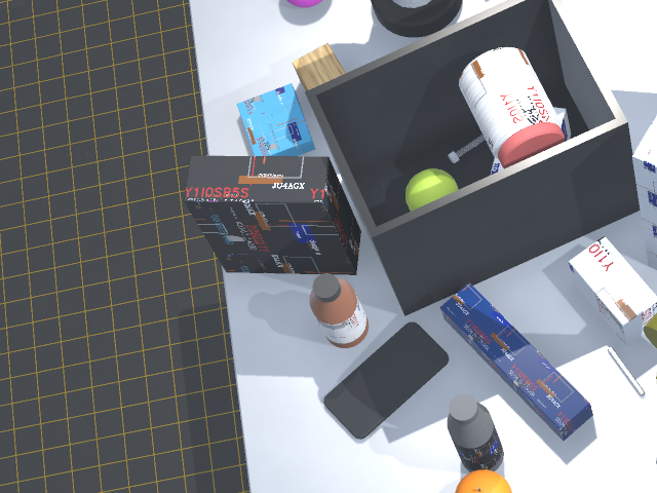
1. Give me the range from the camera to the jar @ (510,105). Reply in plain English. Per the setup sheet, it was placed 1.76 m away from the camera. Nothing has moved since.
The distance between the lens and the jar @ (510,105) is 1.76 m.
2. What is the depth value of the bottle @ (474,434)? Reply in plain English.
Along the camera's viewing axis, the bottle @ (474,434) is 1.73 m out.
